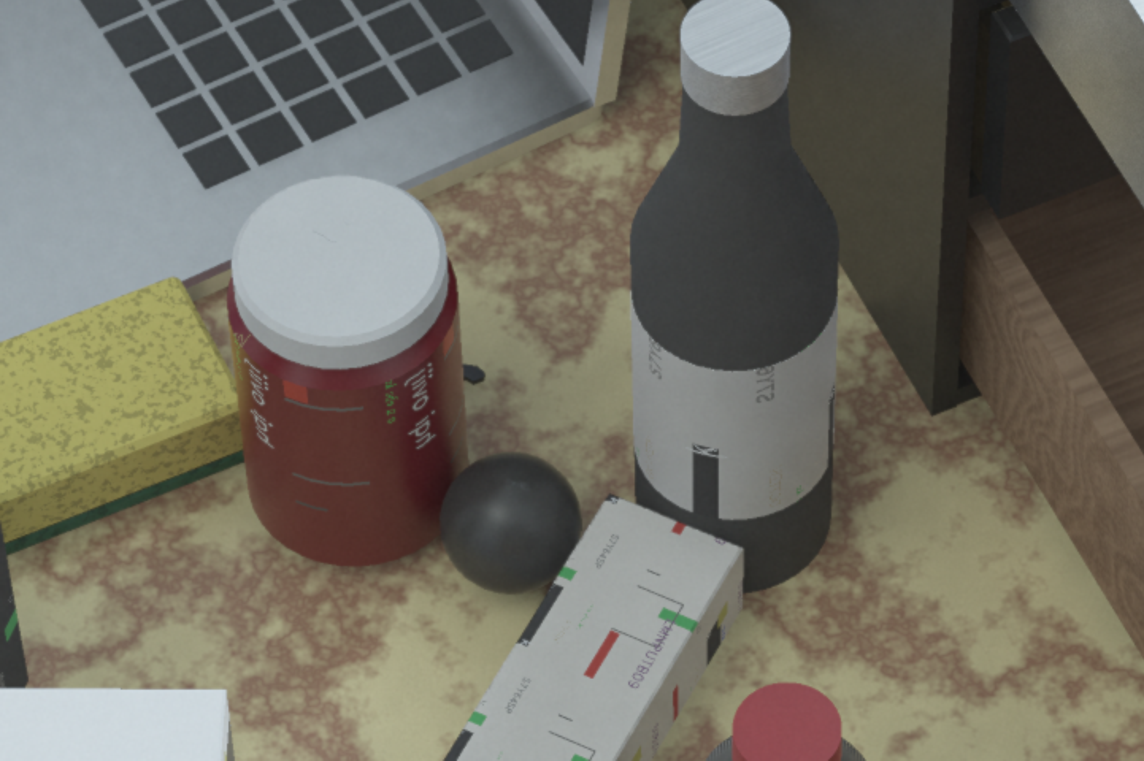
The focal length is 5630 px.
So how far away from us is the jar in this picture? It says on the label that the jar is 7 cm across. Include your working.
Real size = 7.0 cm (as stated)
Opposite edges: (235, 379), (462, 362)
Size in pixels = sqrt((462 - 235)**2 + (379 - 362)**2) = 228 px
Depth = focal length * real size / size in pixels = 5630 * 7.0 / 228 = 172.9 cm
